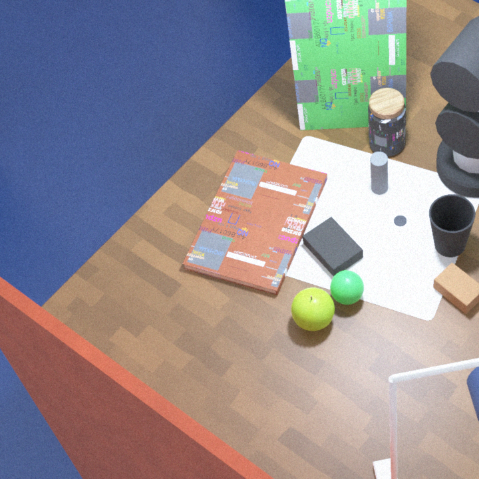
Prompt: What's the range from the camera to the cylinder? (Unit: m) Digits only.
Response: 1.9

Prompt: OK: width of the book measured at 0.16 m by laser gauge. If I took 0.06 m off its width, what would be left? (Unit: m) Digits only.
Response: 0.1

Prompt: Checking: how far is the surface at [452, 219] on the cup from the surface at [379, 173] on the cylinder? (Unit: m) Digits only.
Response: 0.13

